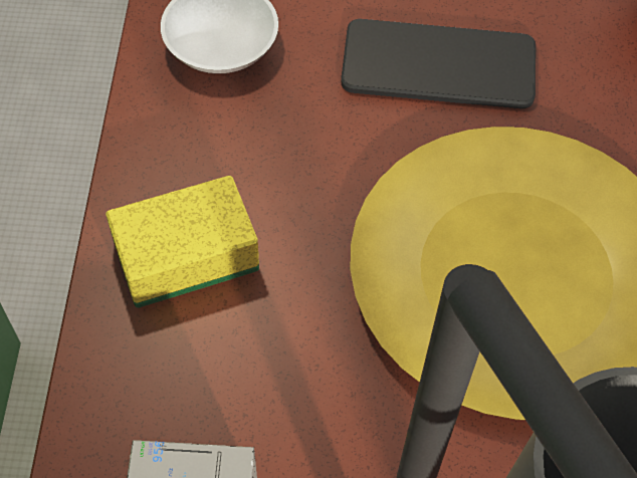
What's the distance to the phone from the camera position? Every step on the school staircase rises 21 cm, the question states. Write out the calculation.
Actual span ≈ 14.5 cm
Endpoints: (344, 54), (535, 72)
Span in the image = √((535 - 344)² + (72 - 54)²) = 192 px
Focal length ≈ 1070 px
Depth = focal length × actual span / span in the image = 1070 × 14.5 / 192 = 80.8 cm
